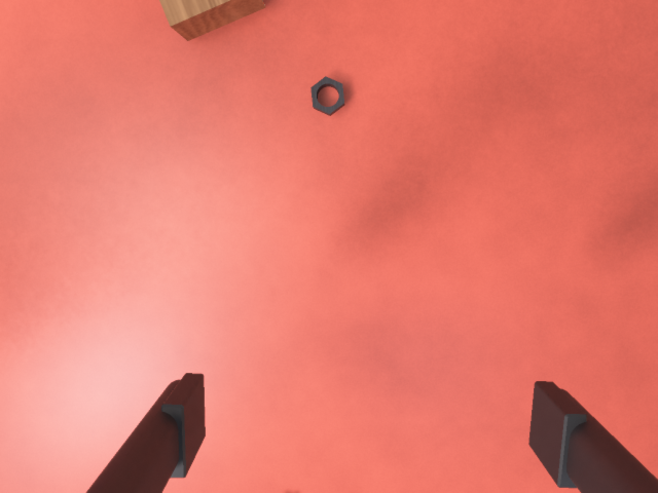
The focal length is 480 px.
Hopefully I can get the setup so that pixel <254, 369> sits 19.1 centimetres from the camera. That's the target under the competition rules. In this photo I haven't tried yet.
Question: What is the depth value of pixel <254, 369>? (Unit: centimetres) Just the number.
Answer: 21.7

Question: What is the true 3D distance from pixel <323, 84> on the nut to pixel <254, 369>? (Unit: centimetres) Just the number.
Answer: 12.7

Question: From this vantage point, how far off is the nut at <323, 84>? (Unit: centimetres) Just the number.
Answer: 19.2

